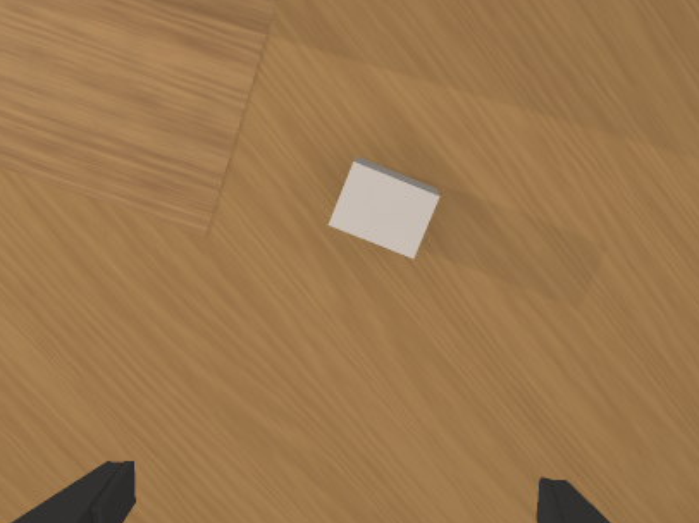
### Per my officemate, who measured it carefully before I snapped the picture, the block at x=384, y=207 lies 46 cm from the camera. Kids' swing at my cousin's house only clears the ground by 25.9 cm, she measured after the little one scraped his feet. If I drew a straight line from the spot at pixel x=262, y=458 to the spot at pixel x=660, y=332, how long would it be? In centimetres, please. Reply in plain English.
Straight line: 28.4 cm.

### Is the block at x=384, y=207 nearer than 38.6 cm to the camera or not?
nope

